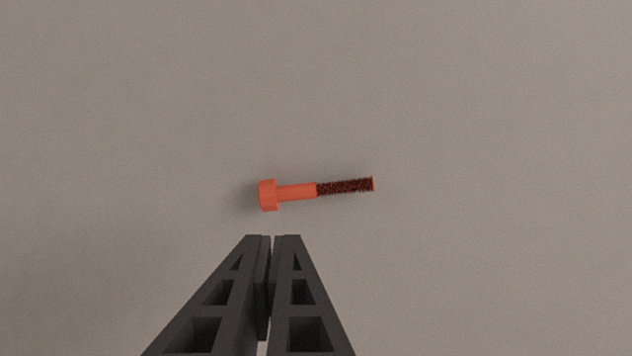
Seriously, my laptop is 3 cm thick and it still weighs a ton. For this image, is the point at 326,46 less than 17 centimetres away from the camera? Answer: Yep
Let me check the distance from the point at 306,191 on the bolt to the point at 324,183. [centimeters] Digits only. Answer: 0.7
